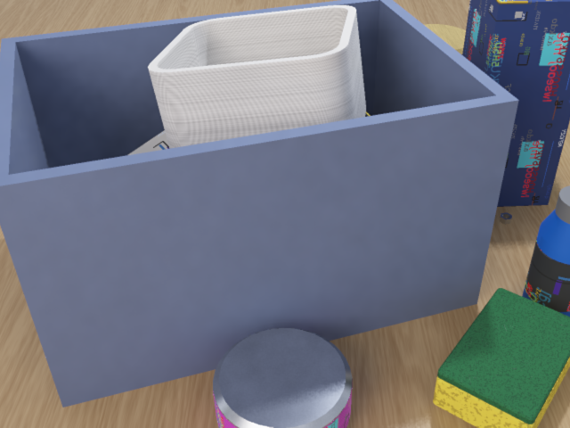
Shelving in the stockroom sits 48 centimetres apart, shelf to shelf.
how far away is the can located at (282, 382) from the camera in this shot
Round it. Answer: 40 centimetres
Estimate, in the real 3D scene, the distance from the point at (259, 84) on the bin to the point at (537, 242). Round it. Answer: 22 centimetres
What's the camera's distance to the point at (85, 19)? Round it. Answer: 100 centimetres
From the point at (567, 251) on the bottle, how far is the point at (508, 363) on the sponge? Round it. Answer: 9 centimetres
